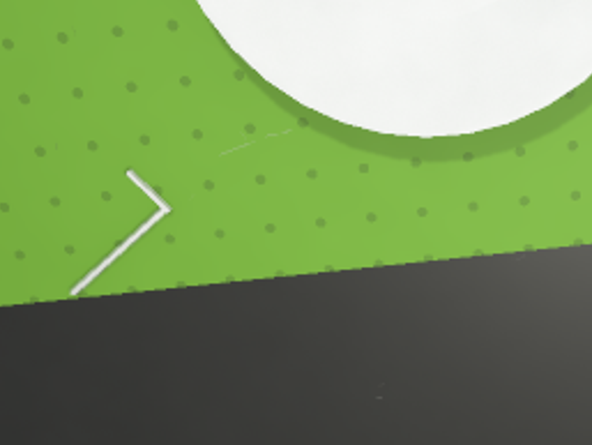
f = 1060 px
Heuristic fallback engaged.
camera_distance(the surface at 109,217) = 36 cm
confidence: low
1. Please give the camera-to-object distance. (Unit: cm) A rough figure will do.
Relative to the camera, the surface at 109,217 sits at a depth of 42 cm.
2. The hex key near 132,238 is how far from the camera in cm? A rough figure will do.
The z-distance from the camera to the hex key near 132,238 is 42 cm.
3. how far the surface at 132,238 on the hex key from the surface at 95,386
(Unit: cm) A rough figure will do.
As the crow flies, the surface at 132,238 on the hex key to the surface at 95,386 is 7 cm.
